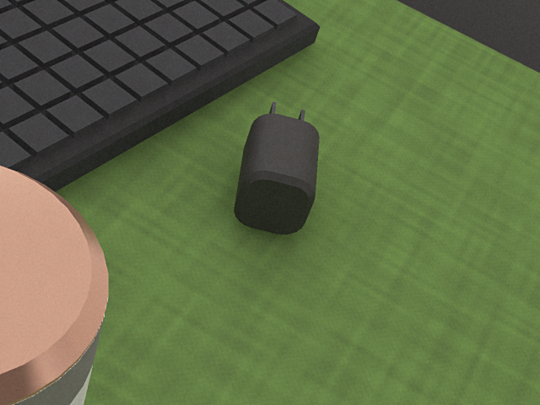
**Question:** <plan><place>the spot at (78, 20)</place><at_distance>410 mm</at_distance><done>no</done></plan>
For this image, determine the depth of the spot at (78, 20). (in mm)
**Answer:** 428 mm

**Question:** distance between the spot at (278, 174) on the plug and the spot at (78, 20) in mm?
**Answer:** 126 mm

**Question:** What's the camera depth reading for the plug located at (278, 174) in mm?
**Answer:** 370 mm

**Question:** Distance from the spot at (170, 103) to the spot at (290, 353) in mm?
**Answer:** 123 mm

